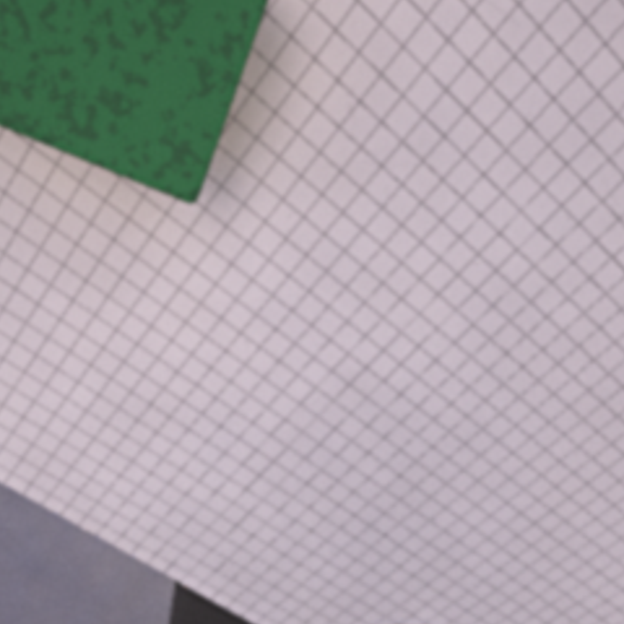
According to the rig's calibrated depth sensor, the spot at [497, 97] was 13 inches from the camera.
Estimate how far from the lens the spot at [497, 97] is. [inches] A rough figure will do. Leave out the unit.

13

